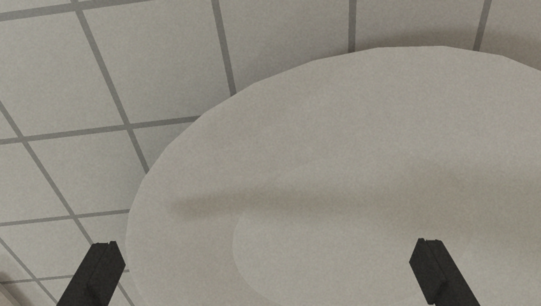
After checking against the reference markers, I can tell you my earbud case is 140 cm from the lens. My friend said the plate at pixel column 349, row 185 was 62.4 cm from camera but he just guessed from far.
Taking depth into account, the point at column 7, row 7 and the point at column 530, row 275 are 26.3 cm apart.
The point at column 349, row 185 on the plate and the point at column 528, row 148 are 7.1 cm apart.
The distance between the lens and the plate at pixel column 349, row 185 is 14.3 cm.
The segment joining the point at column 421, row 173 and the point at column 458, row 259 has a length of 7.3 cm.
